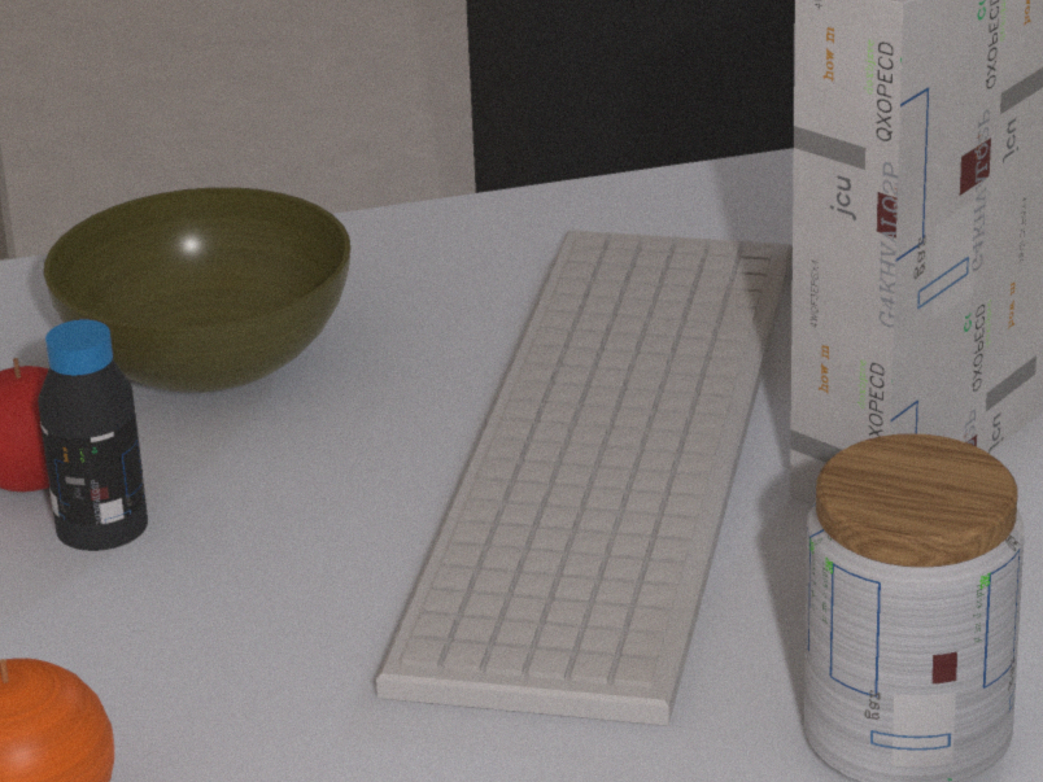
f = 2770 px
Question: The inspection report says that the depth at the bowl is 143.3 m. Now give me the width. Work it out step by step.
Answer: 143.3 m can't be right, so I'll go by the picture.
Distance ≈ 143.3 cm
Edge pixels: (53, 306), (346, 274)
Size in pixels = √((346 - 53)² + (306 - 274)²) = 295 px
Real size = distance · size in pixels / focal length = 143.3 · 295 / 2770 = 15.3 cm
